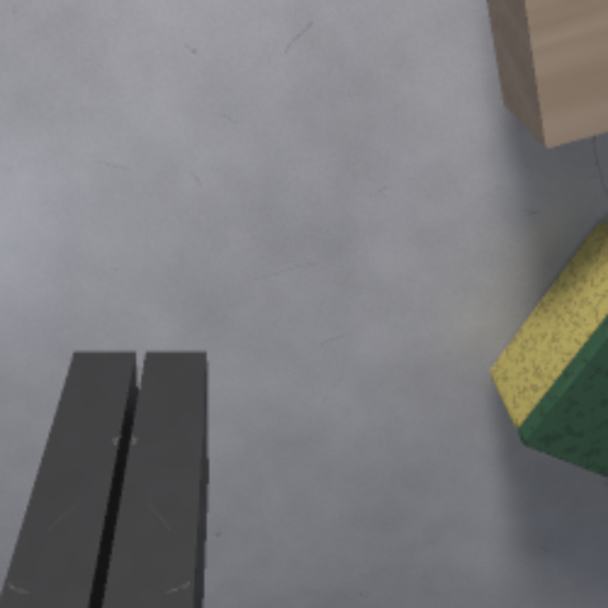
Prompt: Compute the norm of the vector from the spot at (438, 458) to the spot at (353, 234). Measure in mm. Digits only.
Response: 95

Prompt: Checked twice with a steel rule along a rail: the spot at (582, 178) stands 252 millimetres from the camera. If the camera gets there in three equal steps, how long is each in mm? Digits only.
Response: 84

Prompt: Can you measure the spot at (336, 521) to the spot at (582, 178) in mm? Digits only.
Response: 149

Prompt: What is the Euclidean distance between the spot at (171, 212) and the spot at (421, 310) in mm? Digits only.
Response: 85

